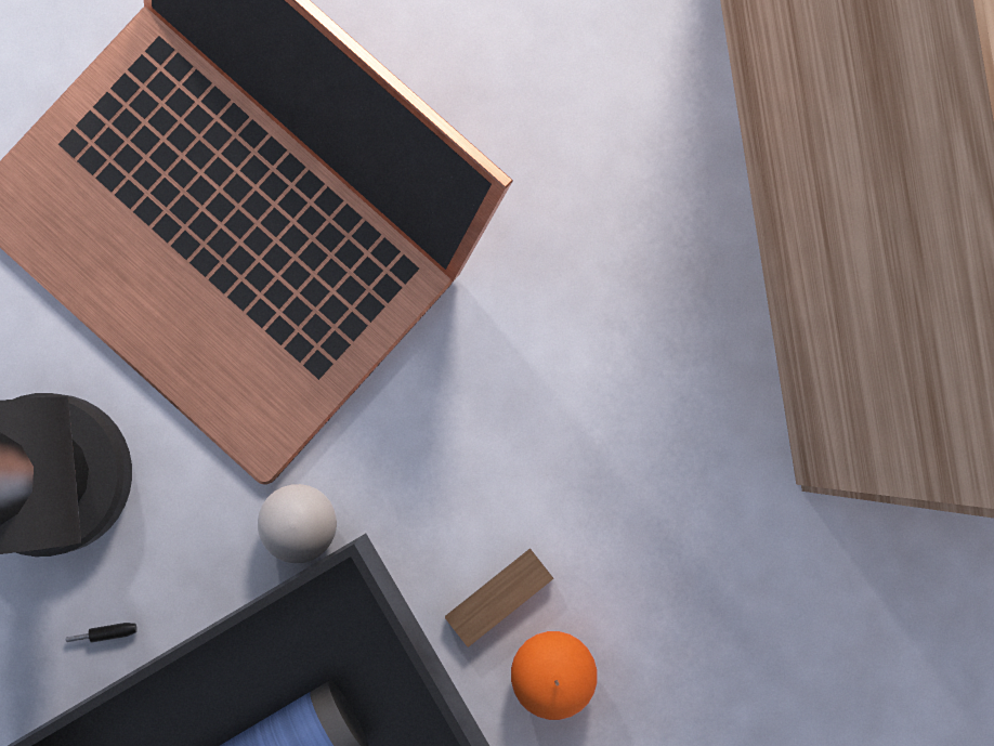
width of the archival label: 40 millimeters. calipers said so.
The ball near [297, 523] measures 55 millimeters across.
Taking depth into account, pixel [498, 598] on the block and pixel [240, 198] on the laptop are 350 millimeters apart.
